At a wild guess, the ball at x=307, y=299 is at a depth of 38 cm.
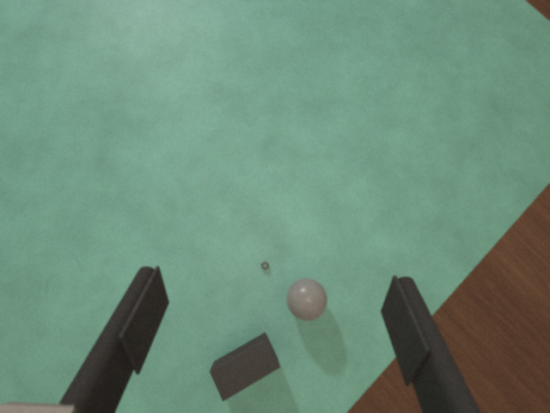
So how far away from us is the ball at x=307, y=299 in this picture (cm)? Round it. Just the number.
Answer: 32
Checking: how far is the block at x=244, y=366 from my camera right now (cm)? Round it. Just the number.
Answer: 32
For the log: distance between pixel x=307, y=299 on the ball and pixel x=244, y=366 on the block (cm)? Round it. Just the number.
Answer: 10
